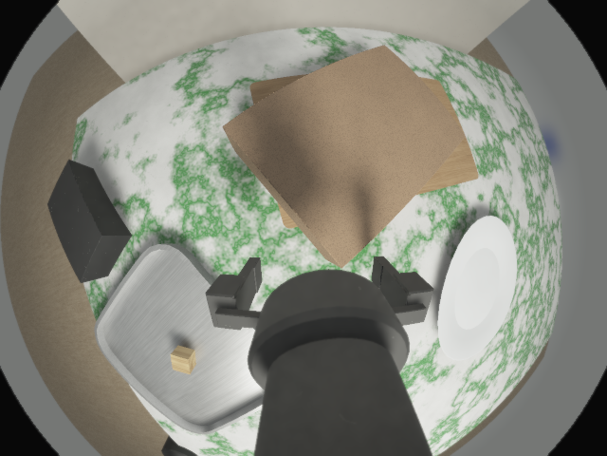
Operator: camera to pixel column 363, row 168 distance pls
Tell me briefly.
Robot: Looks like 18 centimeters.
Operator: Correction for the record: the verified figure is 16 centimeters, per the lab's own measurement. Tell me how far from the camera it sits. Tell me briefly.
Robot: Depth: 16 centimeters.
